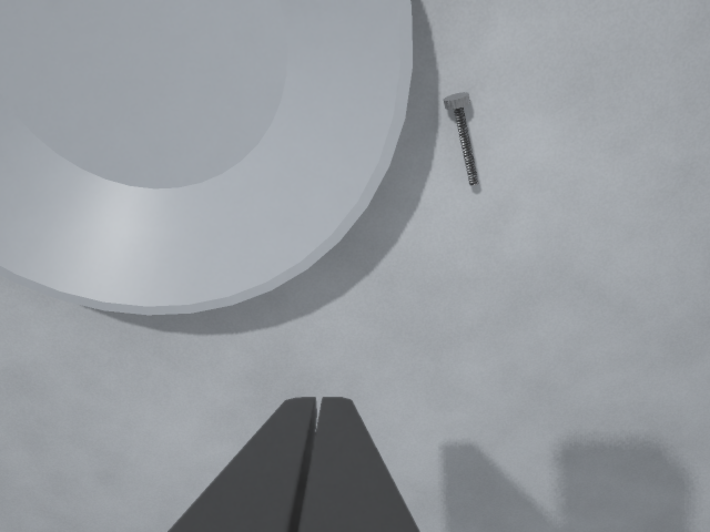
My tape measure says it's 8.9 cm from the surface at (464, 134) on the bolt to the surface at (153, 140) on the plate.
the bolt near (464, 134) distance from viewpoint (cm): 16.3
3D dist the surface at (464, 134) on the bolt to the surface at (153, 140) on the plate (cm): 8.9
